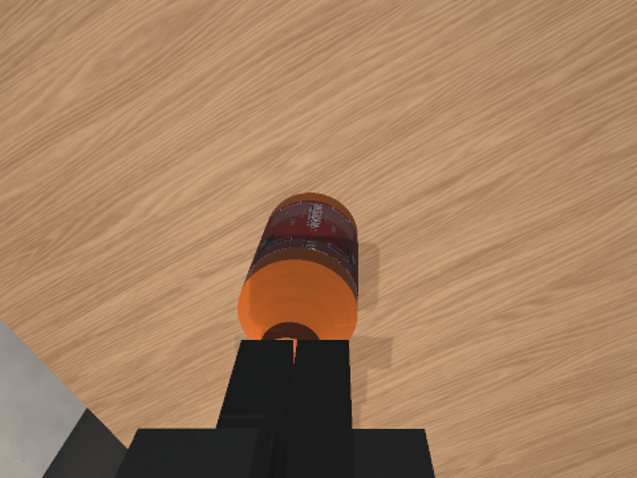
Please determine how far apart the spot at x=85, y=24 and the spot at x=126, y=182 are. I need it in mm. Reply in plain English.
101 millimetres or so.
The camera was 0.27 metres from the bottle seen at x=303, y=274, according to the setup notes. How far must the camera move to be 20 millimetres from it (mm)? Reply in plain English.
Going by the figure you gave, it's 250 millimetres.
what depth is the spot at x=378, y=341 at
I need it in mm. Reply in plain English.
That's 410 millimetres.
